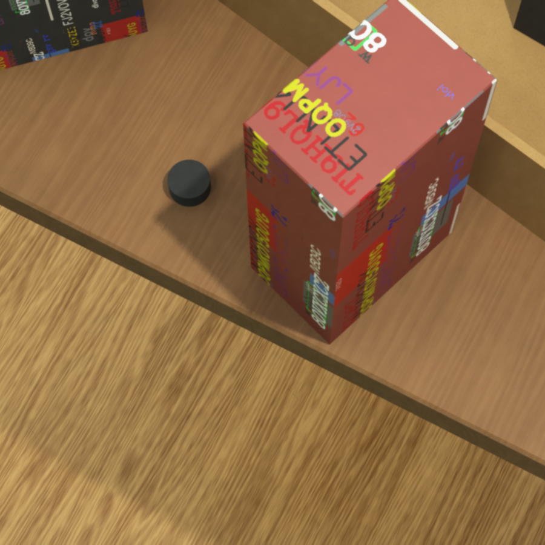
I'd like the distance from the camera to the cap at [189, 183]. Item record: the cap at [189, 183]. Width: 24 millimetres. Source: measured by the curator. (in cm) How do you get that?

Real size = 2.4 cm (given)
Opposite edges: (168, 186), (210, 180)
Apparent size = sqrt((210 - 168)**2 + (186 - 180)**2) = 42 px
Focal length ~ 1410 px
Distance = focal length * real size / apparent size = 1410 * 2.4 / 42 = 80.6 cm
